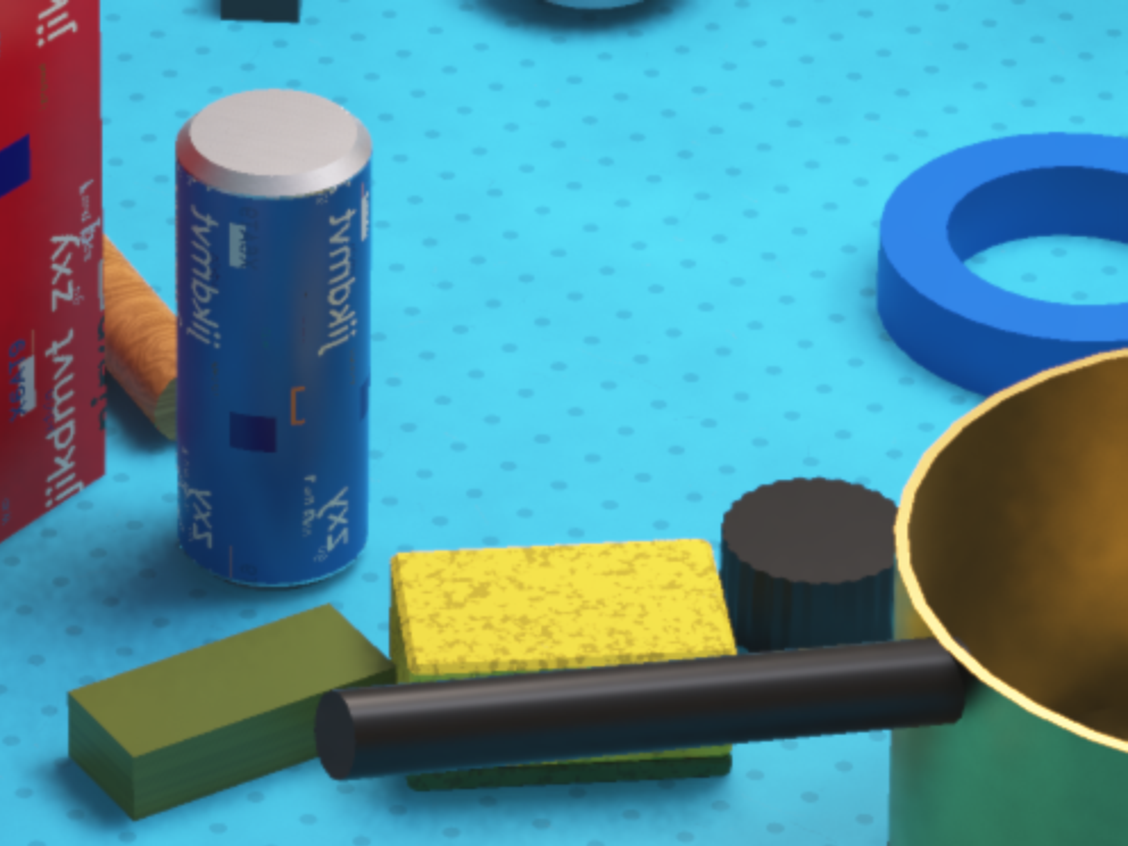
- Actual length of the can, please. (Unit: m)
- The true length of the can, not its pixel size, is 0.14 metres.
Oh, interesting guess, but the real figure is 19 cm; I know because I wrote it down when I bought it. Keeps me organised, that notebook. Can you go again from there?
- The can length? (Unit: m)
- The true length of the can, not its pixel size, is 0.19 metres.
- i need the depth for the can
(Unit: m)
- The can is at a depth of 2.86 metres.
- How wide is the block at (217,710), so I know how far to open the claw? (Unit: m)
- In reality, the block at (217,710) is 0.05 metres wide.
